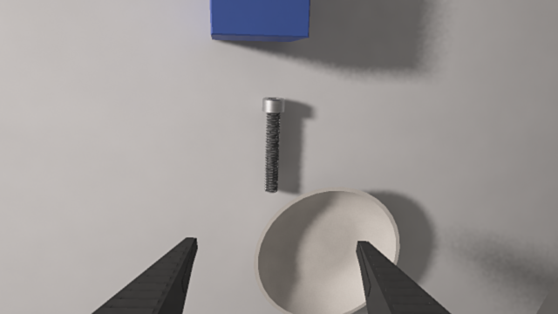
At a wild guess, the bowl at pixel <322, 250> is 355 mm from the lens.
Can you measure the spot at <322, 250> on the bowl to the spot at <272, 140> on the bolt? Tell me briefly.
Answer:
Approximately 102 mm.
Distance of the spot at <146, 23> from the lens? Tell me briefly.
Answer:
214 mm or so.
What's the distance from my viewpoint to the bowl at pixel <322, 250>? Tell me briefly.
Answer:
The depth is 276 mm.
